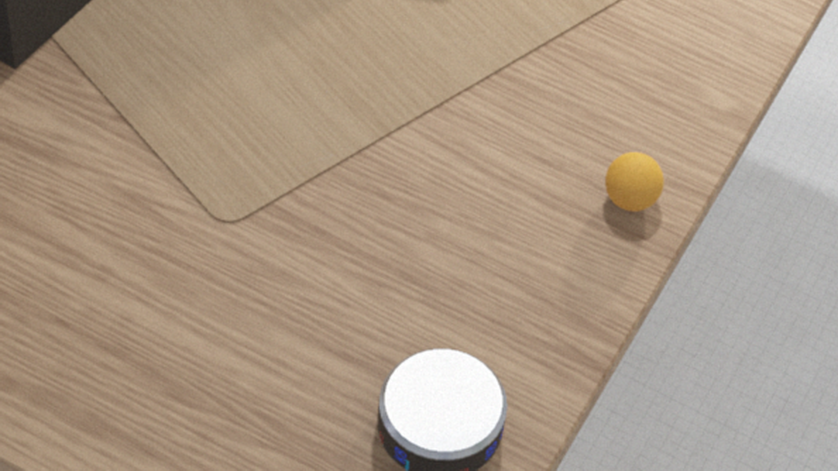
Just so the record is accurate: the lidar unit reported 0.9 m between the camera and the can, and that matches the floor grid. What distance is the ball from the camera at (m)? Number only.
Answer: 1
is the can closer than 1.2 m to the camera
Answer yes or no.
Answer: yes
